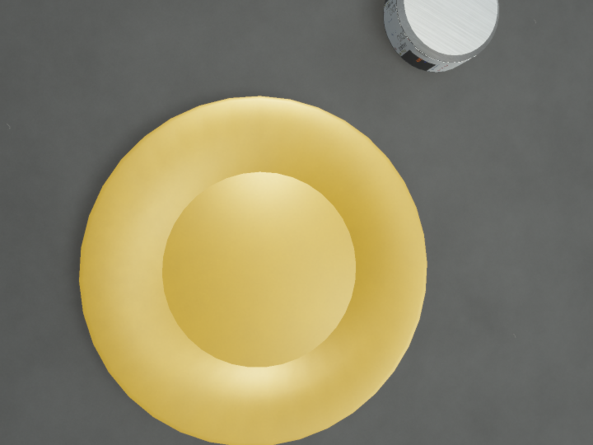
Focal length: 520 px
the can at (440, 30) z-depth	15.3 inches
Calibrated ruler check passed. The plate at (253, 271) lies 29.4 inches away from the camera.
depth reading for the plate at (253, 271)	29.4 inches
